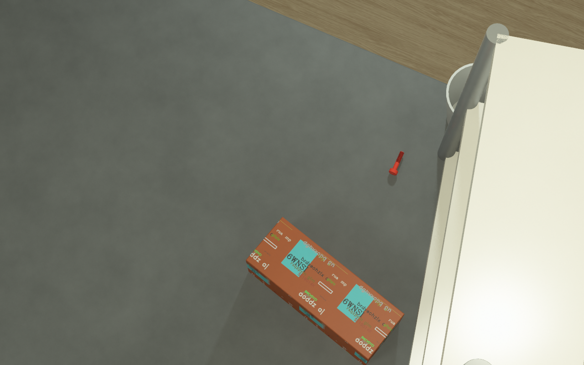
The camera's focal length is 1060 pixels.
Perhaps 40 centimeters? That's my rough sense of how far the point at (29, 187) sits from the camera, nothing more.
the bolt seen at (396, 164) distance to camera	138.2 centimeters.
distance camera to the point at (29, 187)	138.7 centimeters.
